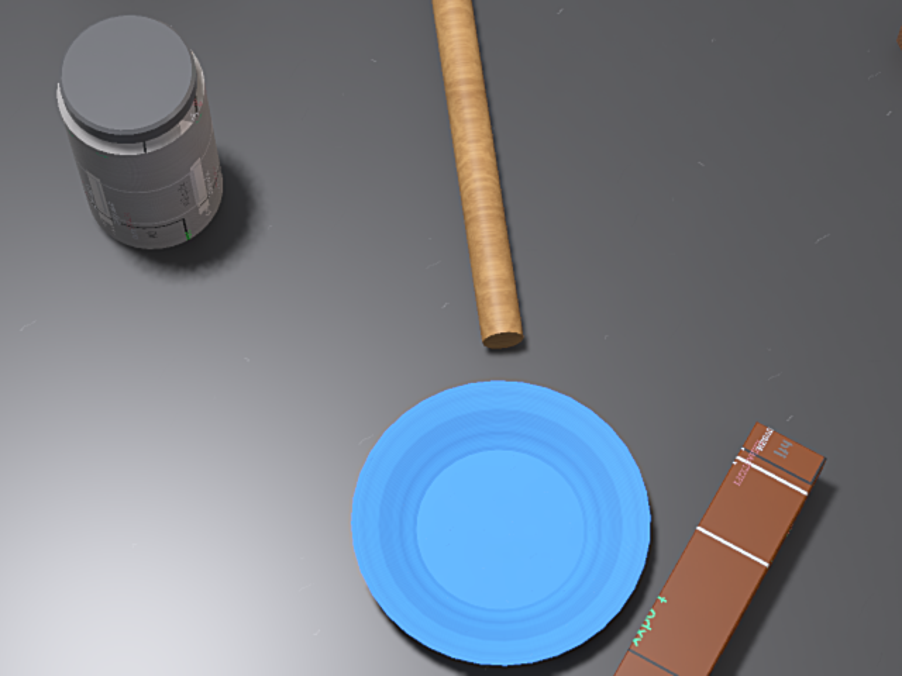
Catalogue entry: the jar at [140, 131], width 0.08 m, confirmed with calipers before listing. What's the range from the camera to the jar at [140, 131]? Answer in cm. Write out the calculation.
Physical size ≈ 8.0 cm (from the question)
Edges: (71, 145), (210, 117)
Size in the image = √((210 − 71)² + (145 − 117)²) = 142 px
Focal length ≈ 2450 px
Depth = focal length × physical size / size in the image = 2450 × 8.0 / 142 = 138.0 cm
